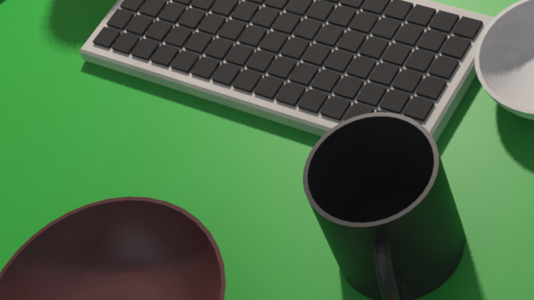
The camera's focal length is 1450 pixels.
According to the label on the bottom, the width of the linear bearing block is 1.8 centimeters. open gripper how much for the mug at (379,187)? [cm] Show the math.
Distance from the camera ≈ 89.0 cm
Opposite edges: (327, 242), (448, 186)
Apparent span = √((448 - 327)² + (242 - 186)²) = 133 px
True span = distance from the camera × apparent span / focal length = 89.0 × 133 / 1450 = 8.2 cm
